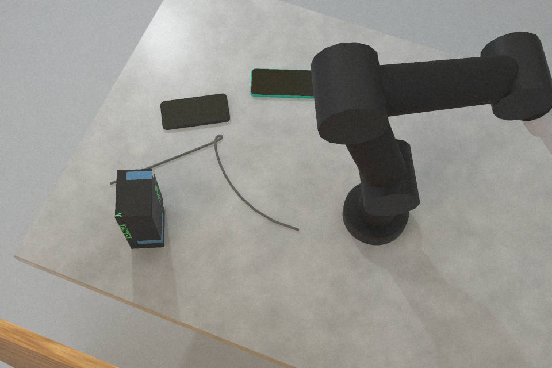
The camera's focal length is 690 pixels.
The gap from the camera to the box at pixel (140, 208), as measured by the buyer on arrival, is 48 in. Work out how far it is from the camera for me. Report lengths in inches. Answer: 48 in
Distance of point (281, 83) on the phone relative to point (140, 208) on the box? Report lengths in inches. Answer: ~19 in
